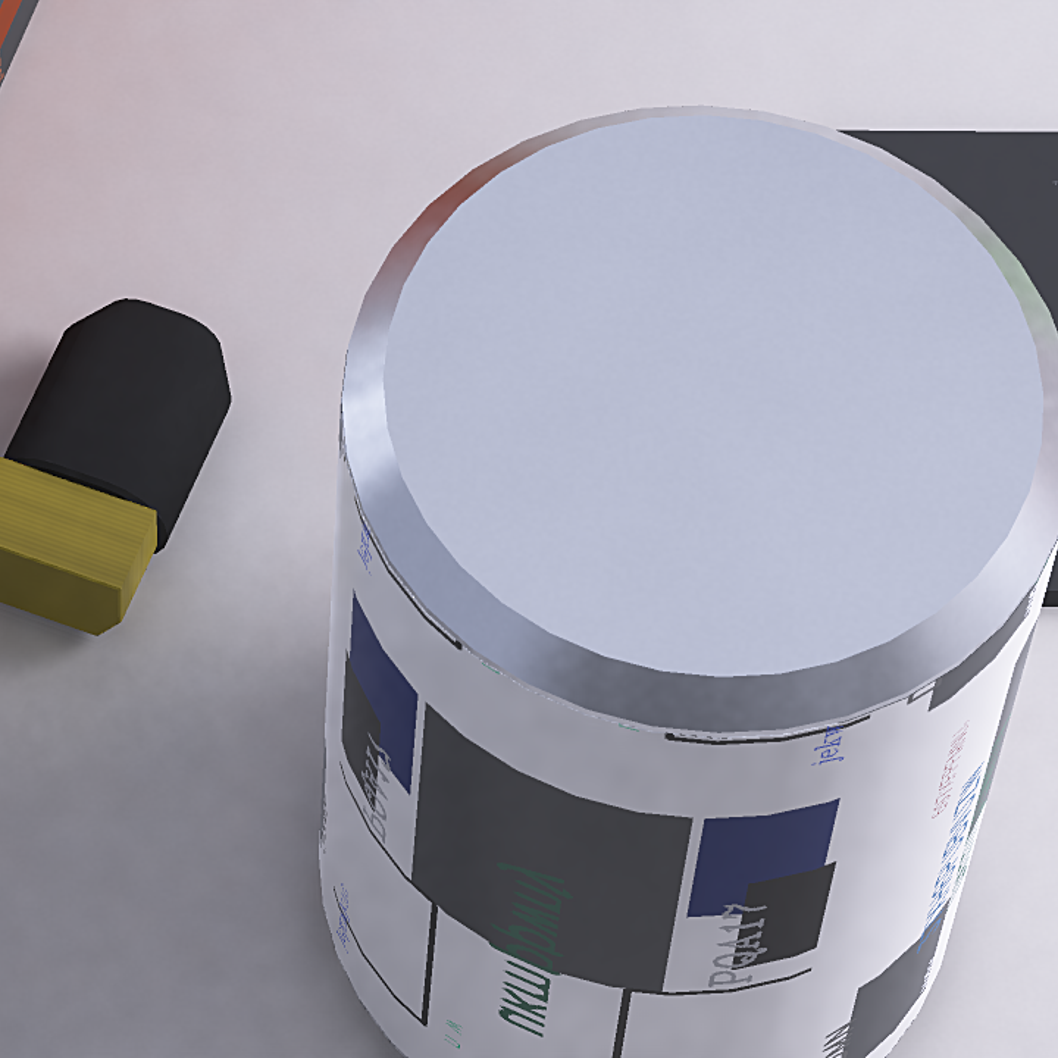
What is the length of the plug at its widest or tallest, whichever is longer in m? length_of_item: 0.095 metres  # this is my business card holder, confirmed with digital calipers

0.041 metres

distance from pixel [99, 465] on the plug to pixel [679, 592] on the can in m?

0.131 metres

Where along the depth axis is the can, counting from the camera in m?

0.526 metres

